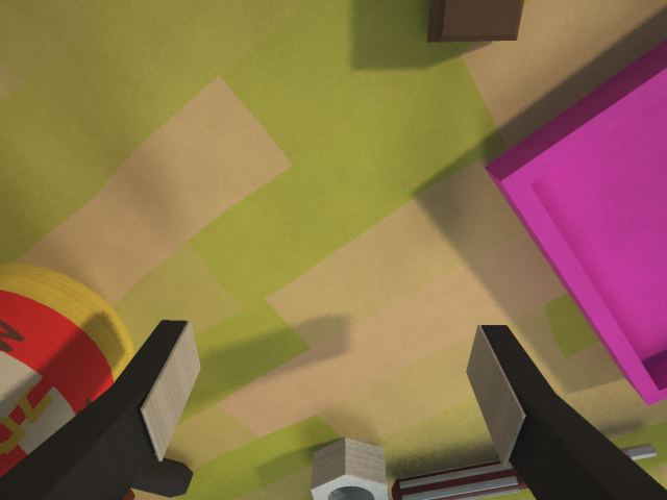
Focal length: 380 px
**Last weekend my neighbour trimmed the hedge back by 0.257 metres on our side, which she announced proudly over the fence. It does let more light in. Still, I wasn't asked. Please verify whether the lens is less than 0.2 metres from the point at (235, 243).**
Yes.

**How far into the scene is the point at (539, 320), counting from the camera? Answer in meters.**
0.138 metres.

